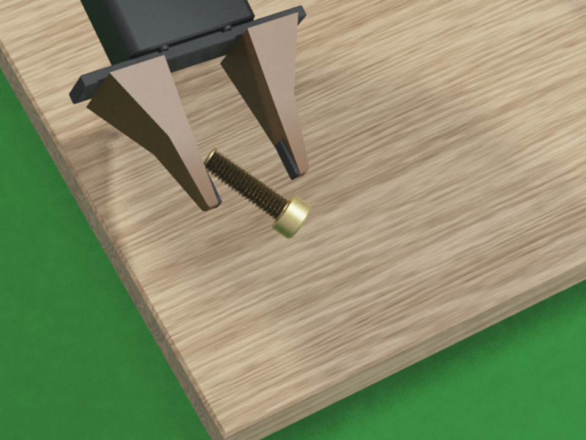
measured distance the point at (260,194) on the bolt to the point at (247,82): 59 mm.
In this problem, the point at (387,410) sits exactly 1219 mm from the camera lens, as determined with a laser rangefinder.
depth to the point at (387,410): 1219 mm.
